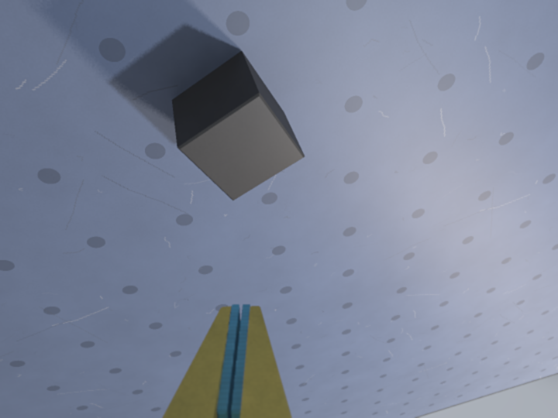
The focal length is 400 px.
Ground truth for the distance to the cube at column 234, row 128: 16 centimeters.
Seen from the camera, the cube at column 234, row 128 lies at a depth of 16 centimeters.
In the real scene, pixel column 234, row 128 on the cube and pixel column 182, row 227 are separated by 10.7 centimeters, point to point.
